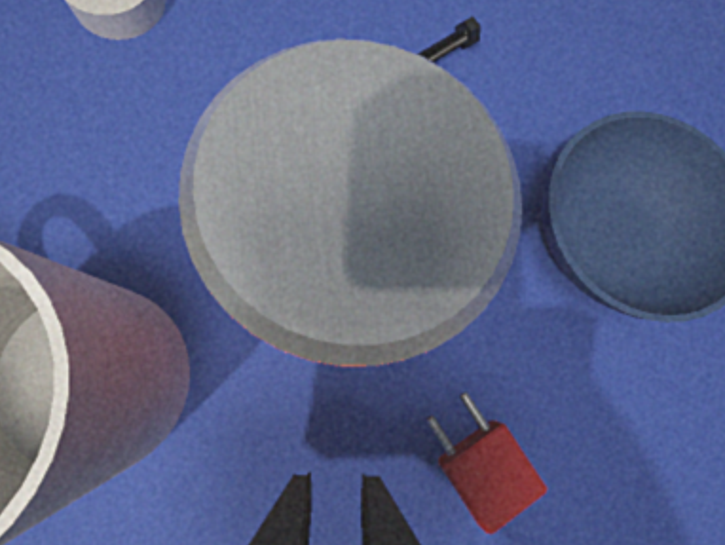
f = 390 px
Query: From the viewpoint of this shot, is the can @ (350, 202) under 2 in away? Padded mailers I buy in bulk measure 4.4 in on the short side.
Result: no
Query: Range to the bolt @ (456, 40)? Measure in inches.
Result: 8.6 in
